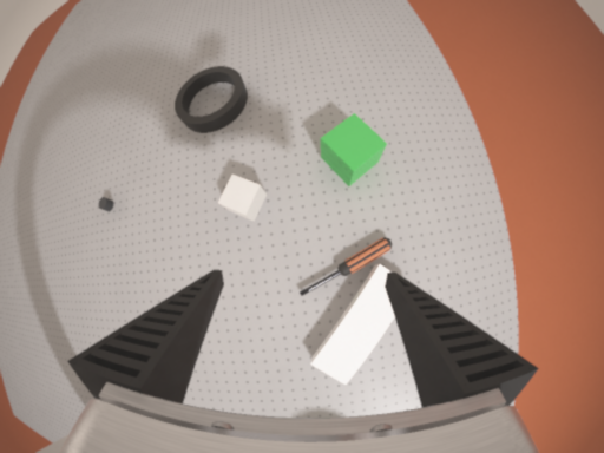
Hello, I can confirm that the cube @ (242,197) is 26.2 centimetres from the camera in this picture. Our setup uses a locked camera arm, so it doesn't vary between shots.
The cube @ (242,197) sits 26.2 centimetres from the camera.
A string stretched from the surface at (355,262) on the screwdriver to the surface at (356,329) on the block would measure 6.8 centimetres.
